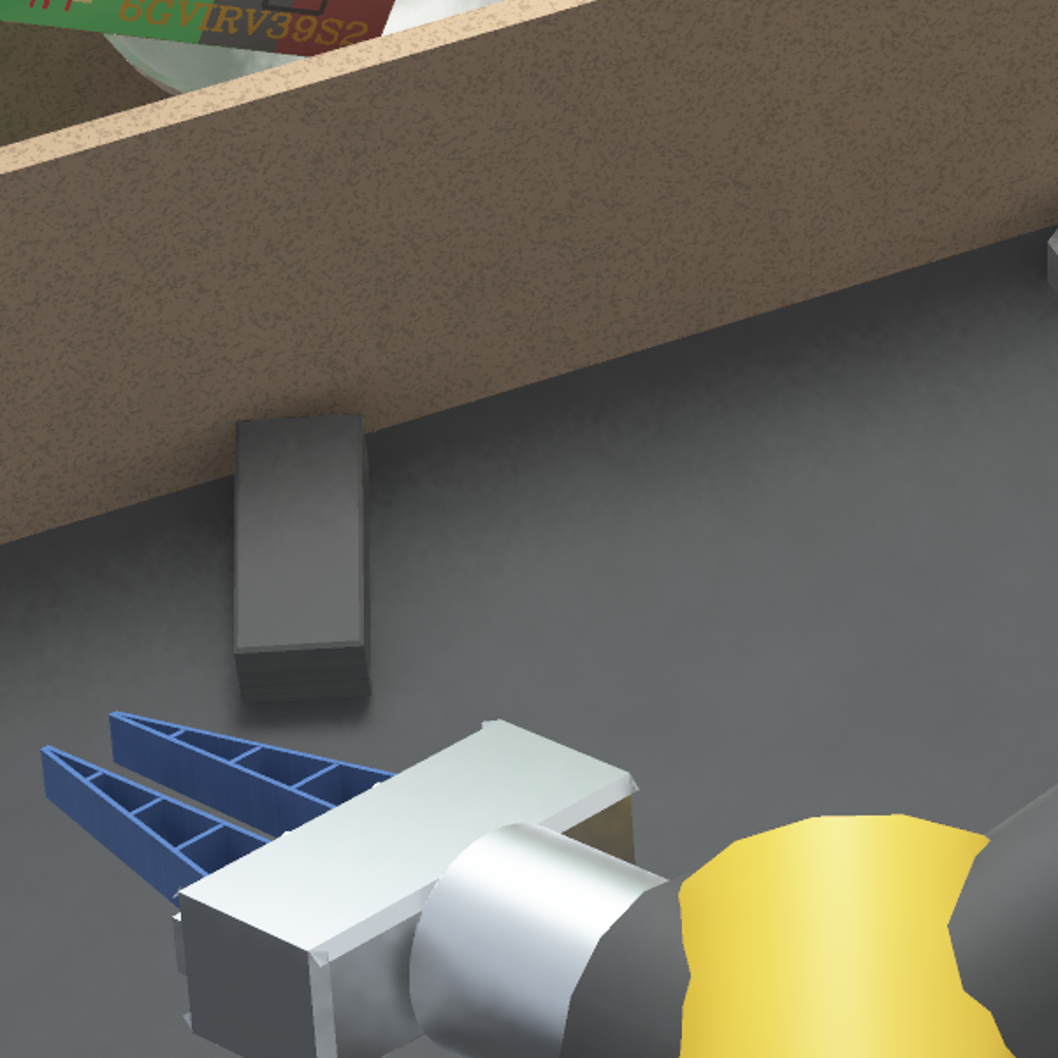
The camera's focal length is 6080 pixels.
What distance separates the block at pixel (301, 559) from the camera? 1.93m
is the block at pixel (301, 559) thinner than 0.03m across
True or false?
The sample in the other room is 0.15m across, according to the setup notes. false
